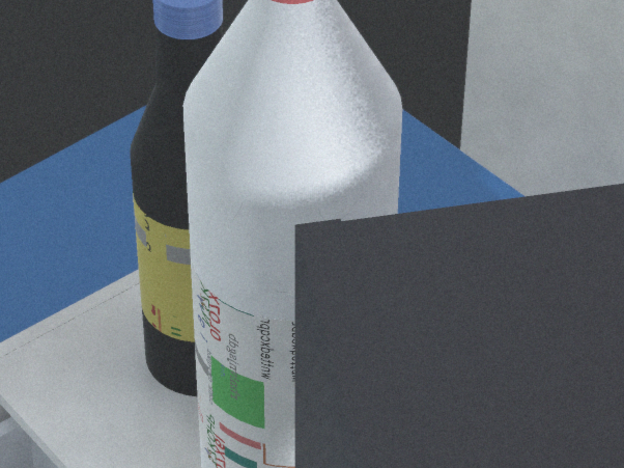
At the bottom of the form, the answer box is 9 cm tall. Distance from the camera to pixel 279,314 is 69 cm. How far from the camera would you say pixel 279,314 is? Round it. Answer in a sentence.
The camera is 69 cm from pixel 279,314.
